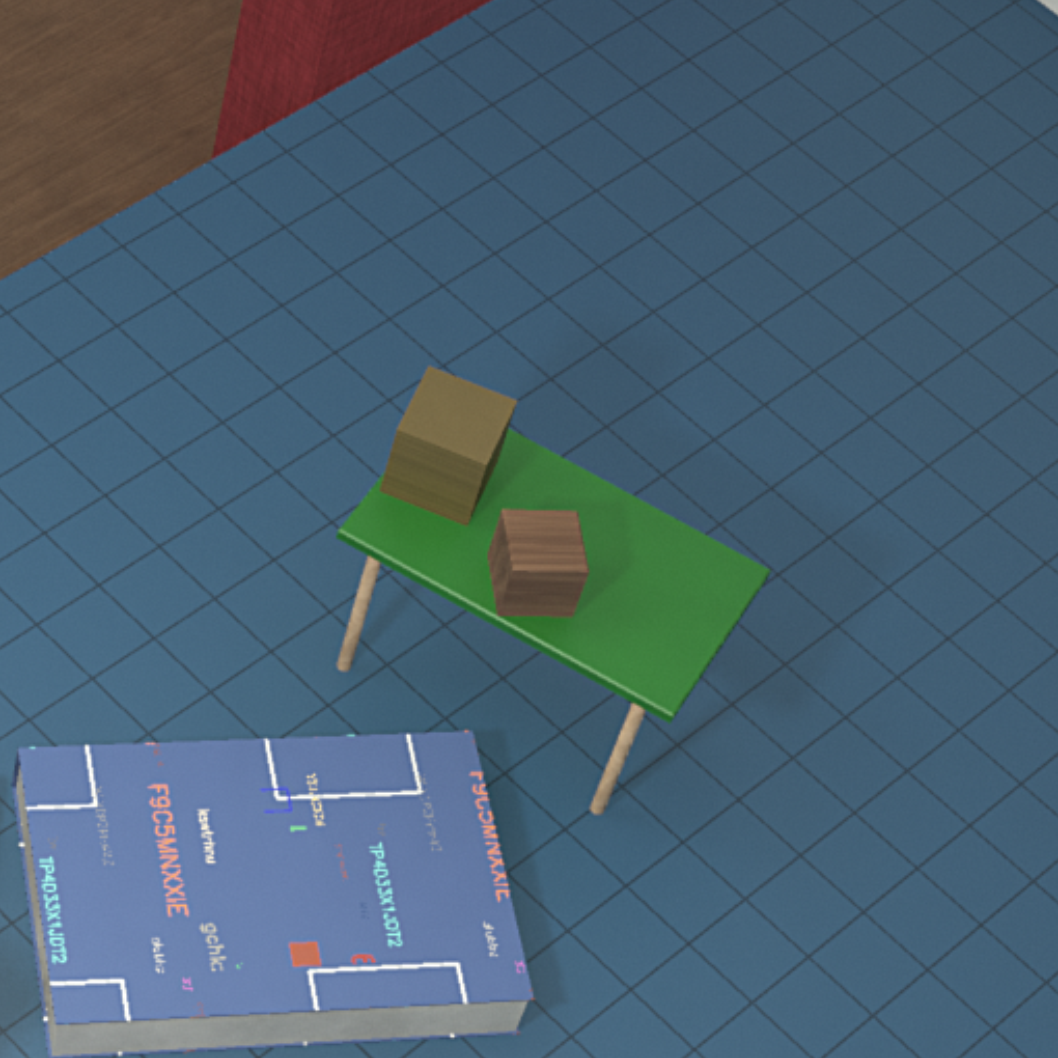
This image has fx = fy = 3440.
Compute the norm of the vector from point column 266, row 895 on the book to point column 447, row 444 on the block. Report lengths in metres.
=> About 0.25 m, straight-line.
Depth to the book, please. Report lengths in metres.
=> About 1.74 m.
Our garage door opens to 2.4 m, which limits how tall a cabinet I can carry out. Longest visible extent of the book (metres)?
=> Roughly 0.25 m at its longest.
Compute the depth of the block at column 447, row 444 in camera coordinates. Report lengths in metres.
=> Roughly 1.76 m.
